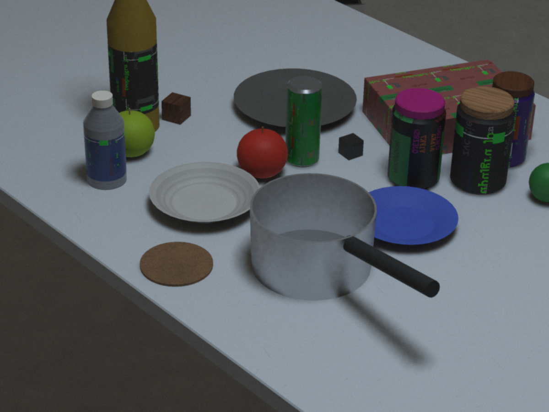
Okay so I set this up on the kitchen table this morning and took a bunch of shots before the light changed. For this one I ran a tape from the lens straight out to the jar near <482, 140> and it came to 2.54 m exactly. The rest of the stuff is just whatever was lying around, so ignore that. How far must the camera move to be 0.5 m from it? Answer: 2.04 m
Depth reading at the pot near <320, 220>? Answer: 2.48 m
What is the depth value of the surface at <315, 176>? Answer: 2.44 m
